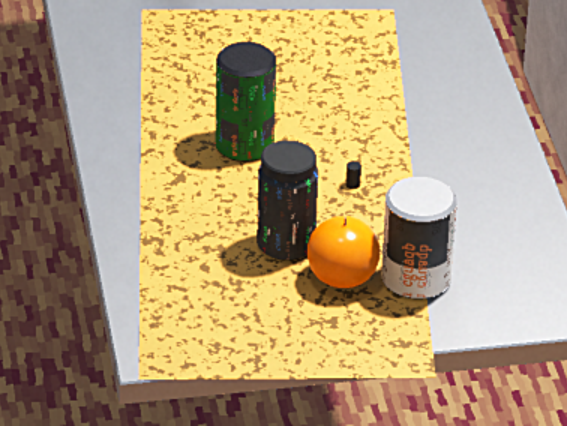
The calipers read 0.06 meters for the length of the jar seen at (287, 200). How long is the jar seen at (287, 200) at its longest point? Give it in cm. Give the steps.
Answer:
Physical size ≈ 6.0 cm (given)
There's nothing to calculate: the length is 6.0 cm.
